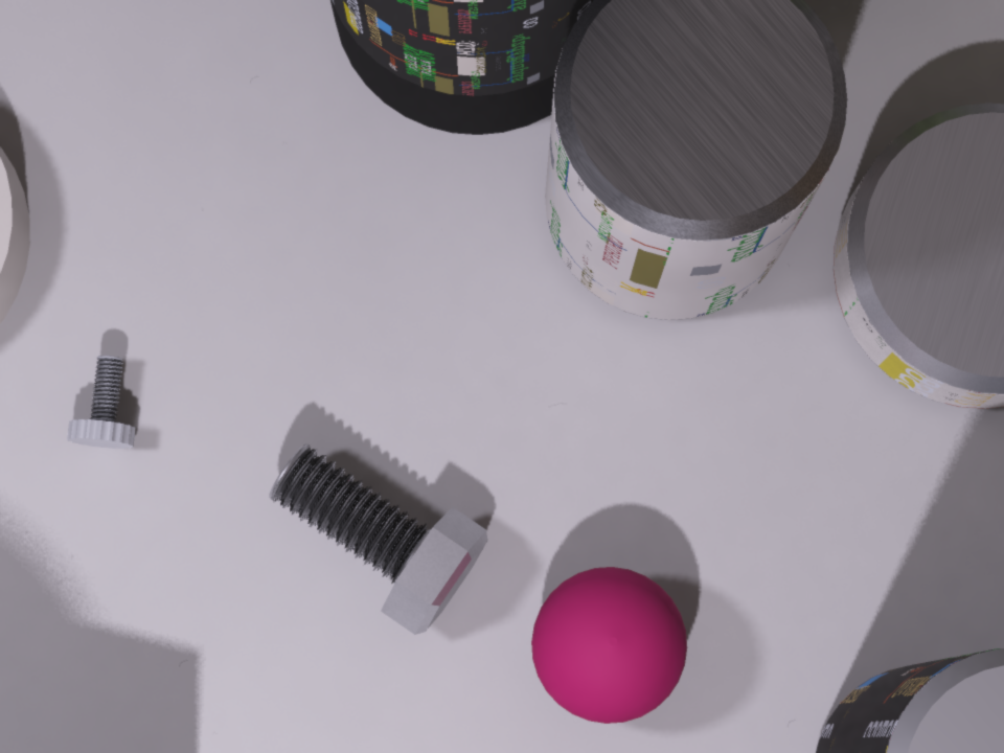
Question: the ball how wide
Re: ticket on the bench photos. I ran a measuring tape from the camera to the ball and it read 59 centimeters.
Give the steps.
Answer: Depth ≈ 59.0 cm (as stated)
Endpoints: (554, 699), (664, 590)
Apparent size = √((664 - 554)² + (699 - 590)²) = 155 px
Focal length ≈ 2140 px
True size = depth × apparent size / focal length = 59.0 × 155 / 2140 = 4.3 cm
